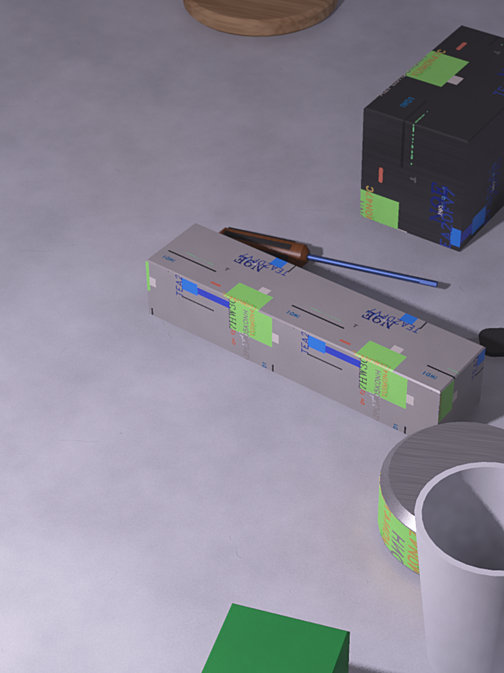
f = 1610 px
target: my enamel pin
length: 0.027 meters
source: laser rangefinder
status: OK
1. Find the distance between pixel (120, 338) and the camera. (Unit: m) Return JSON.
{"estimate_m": 0.903}
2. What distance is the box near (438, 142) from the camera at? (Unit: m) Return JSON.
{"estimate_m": 0.925}
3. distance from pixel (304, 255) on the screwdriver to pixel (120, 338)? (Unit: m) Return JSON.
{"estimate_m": 0.122}
